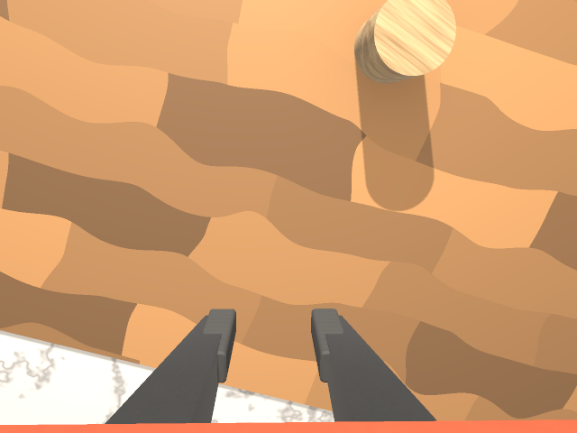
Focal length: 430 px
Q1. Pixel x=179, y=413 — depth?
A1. about 6.2cm

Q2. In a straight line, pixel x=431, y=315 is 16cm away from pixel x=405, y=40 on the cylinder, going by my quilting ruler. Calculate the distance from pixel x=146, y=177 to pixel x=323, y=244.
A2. about 10.5cm

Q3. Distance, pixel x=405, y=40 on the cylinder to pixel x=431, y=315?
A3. 16cm

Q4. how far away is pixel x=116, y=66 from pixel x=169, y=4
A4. about 4.1cm

